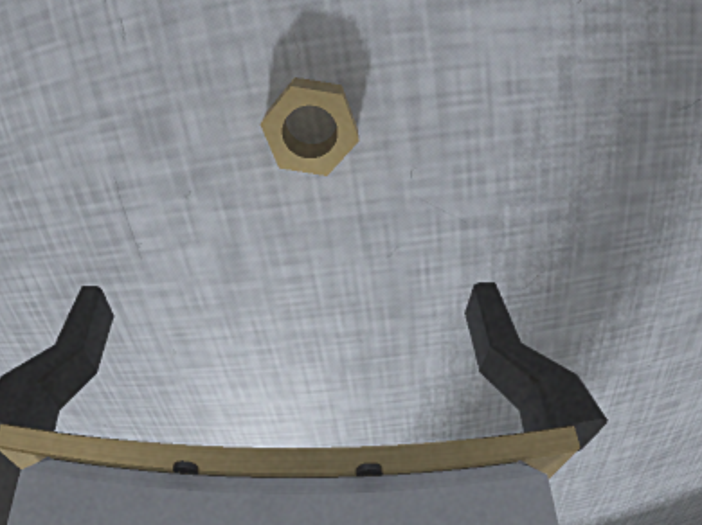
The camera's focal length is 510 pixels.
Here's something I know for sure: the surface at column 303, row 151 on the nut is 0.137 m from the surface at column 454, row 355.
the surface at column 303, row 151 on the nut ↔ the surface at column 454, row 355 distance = 0.137 m
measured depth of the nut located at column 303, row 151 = 0.192 m
